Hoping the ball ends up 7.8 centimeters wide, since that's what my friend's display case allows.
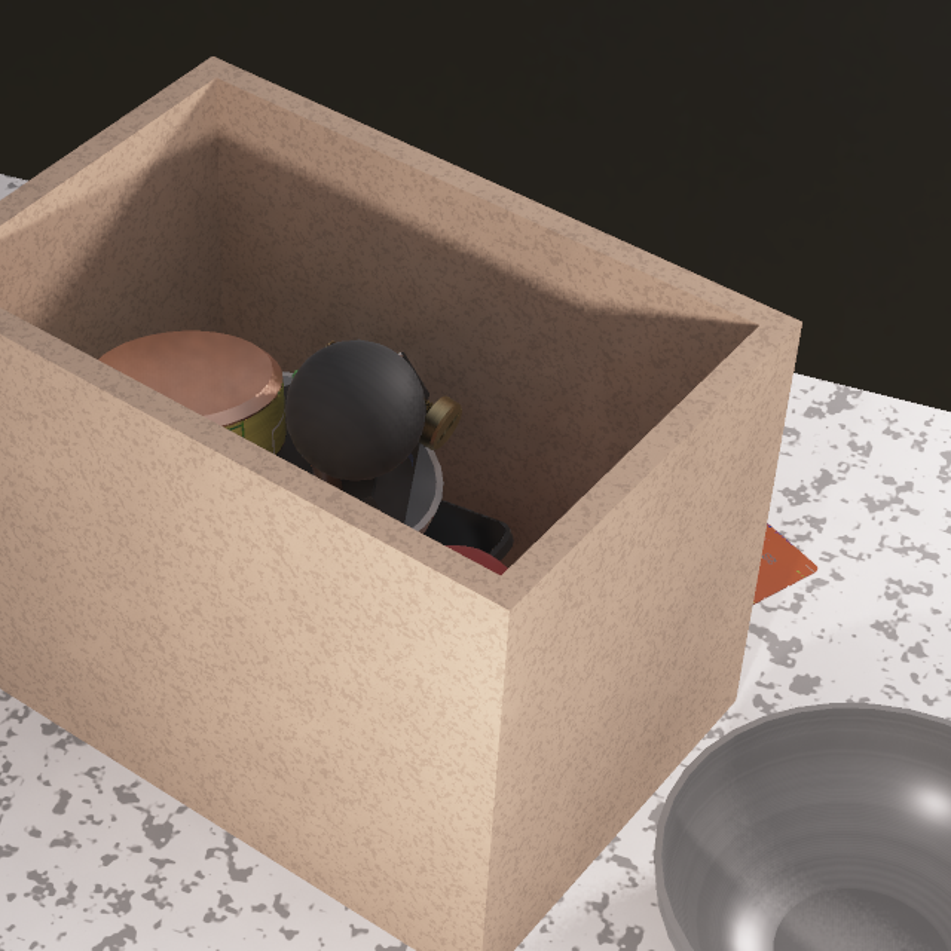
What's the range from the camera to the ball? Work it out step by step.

Actual size: about 5.6 cm
Edge pixels: (286, 410), (425, 410)
Size in the image = 425 - 286 = 139 px
Focal length: about 2500 px
Depth = focal length * actual size / size in the image = 2500 * 5.6 / 139 = 100.7 cm
